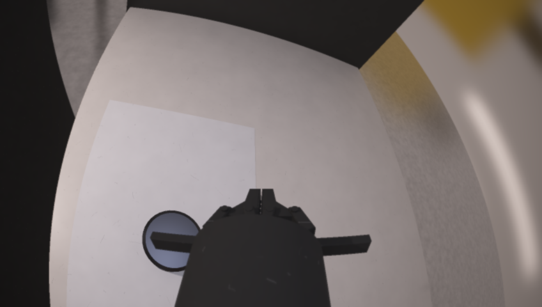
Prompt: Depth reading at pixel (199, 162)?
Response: 0.403 meters

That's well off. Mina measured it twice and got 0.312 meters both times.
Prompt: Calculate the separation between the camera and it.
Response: 0.312 meters

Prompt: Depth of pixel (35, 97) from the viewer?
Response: 0.379 meters

